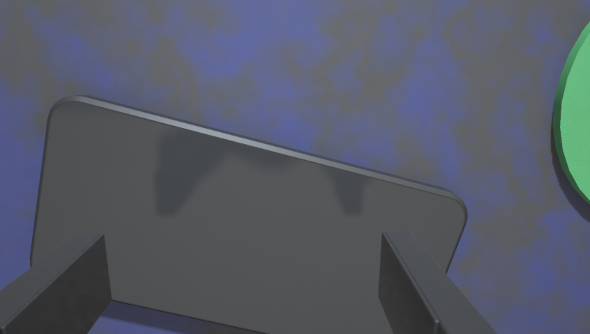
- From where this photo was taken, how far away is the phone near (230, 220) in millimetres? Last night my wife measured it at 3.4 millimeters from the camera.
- It looks closer to 141 millimeters, so I'd double-check that 3.4 millimeters.
